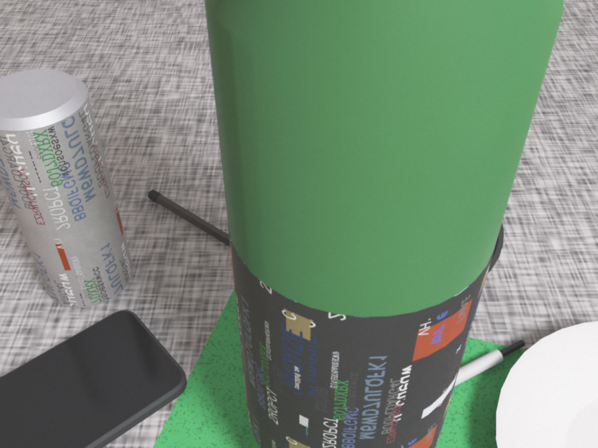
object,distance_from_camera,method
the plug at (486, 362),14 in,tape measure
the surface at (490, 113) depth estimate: 6 in
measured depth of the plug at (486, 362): 14 in
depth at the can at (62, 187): 13 in
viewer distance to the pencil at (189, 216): 18 in
